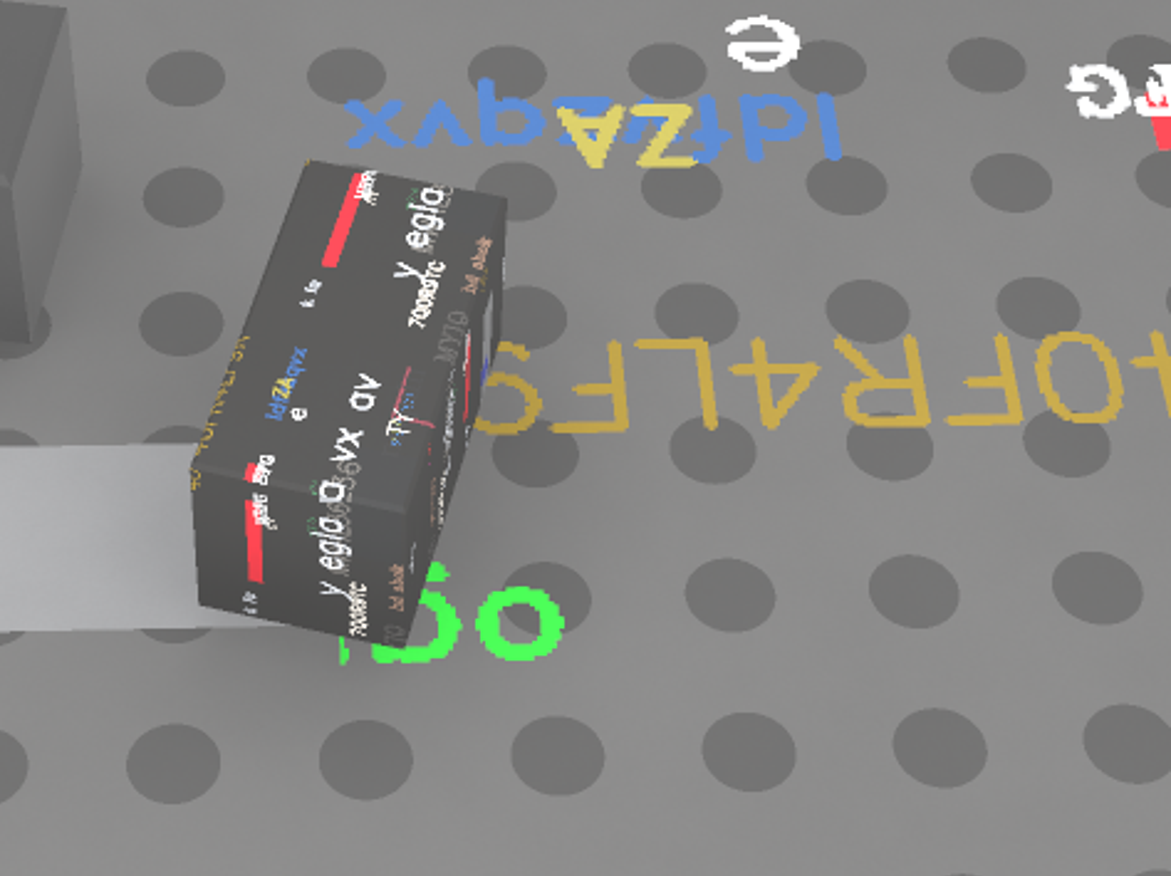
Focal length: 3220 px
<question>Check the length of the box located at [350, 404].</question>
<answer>Along its longest axis, the box located at [350, 404] measures 0.078 m.</answer>
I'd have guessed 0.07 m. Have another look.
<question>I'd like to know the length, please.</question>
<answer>Along its longest axis, the box located at [350, 404] measures 0.078 m.</answer>
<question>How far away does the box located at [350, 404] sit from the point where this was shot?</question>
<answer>The box located at [350, 404] sits 0.513 m from the camera.</answer>
